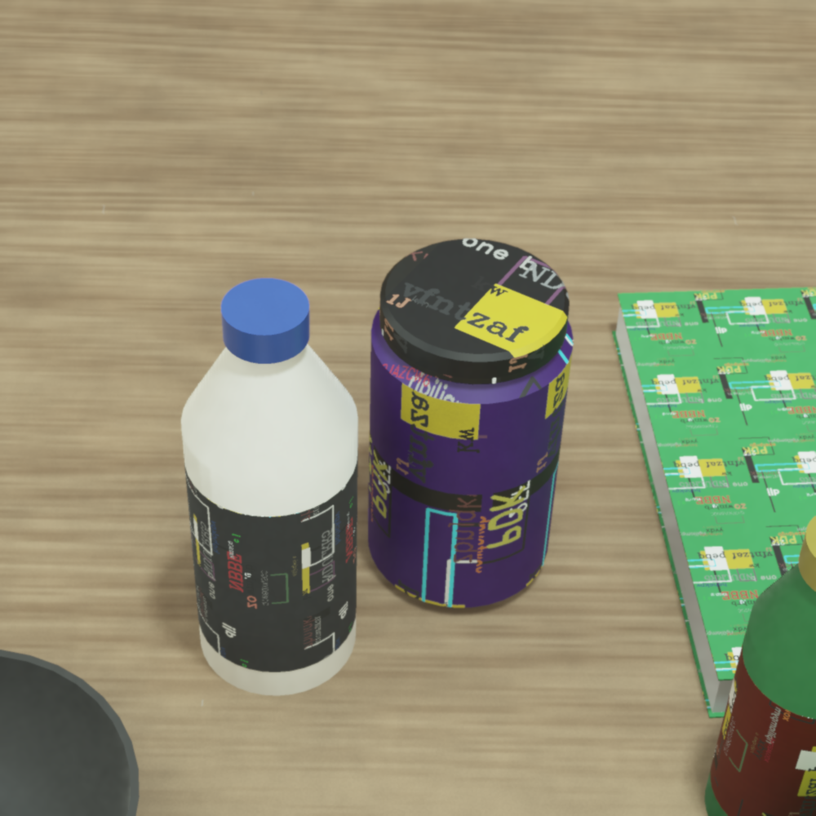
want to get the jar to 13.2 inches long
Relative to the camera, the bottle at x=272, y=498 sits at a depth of 23.7 inches.
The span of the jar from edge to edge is 3 inches.
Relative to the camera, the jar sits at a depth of 25 inches.
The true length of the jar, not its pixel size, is 6 inches.
